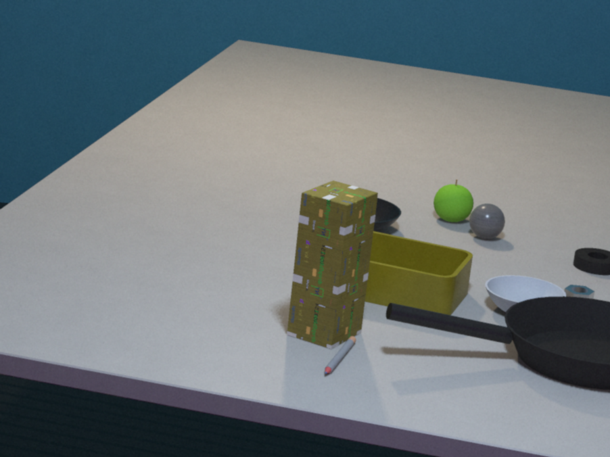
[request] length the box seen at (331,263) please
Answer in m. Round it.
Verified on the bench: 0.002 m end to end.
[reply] 0.002 m can't be right. It looks like about 0.2 m.
